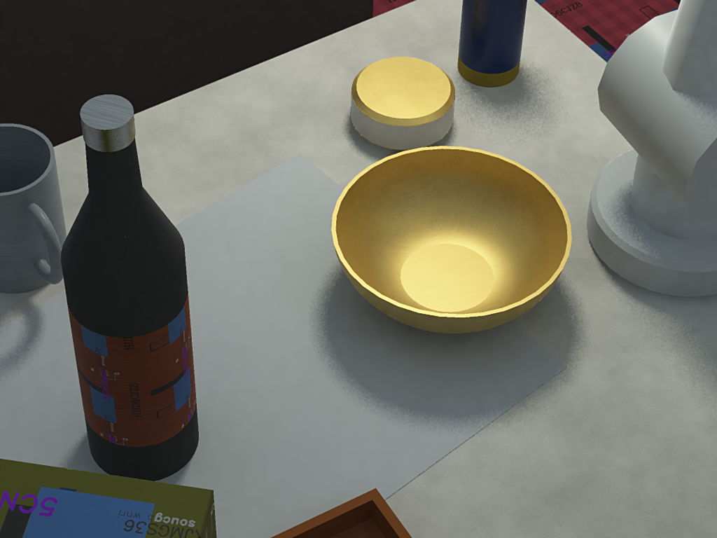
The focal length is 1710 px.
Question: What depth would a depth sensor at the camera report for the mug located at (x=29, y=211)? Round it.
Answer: approximately 121 centimeters

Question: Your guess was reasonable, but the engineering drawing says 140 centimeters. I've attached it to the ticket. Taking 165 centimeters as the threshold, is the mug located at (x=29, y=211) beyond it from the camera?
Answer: no

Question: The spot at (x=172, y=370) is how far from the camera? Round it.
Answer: approximately 126 centimeters

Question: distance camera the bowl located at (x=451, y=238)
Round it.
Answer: approximately 152 centimeters

